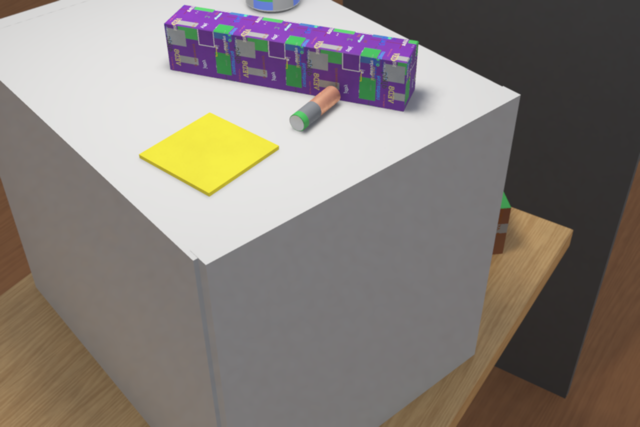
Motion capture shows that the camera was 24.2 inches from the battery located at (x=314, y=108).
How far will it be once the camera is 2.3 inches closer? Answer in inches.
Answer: 21.9 inches
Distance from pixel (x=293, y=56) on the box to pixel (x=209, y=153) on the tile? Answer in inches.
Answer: approximately 4.4 inches
